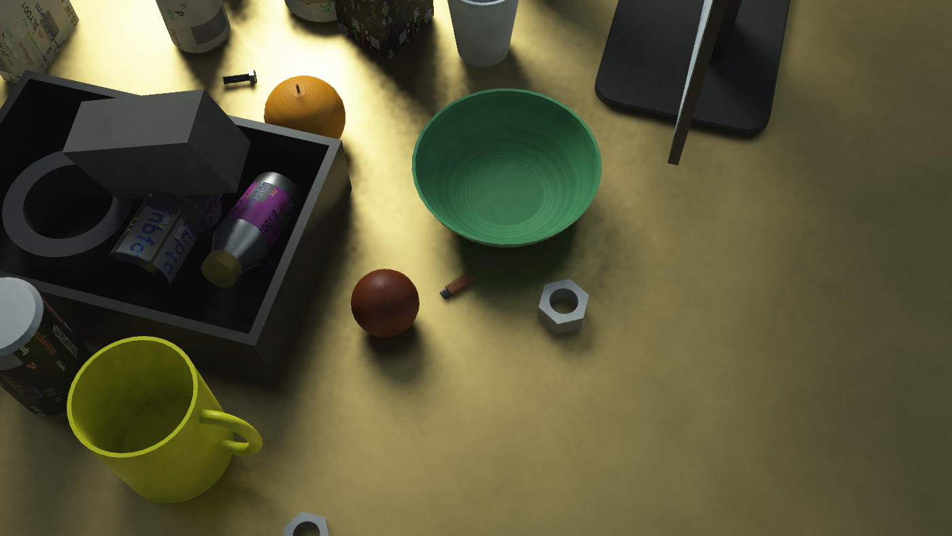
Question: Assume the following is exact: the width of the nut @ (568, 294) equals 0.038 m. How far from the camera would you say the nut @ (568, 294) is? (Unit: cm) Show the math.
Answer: Real size = 3.8 cm, as given
Opposite edges: (540, 300), (585, 312)
Size in the image = √((585 − 540)² + (312 − 300)²) = 47 px
Focal length ≈ 970 px
Distance from the camera = focal length × real size / size in the image = 970 × 3.8 / 47 = 78.4 cm
